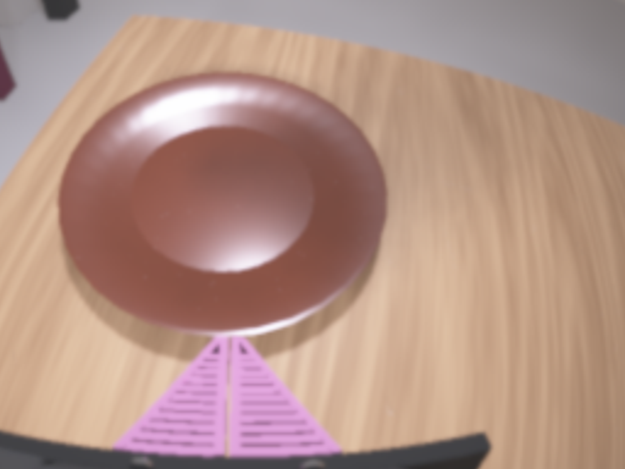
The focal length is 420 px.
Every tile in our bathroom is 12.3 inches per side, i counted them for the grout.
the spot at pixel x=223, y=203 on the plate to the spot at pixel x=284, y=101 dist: 4.1 inches
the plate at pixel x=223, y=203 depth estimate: 10.8 inches
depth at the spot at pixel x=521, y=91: 16.5 inches
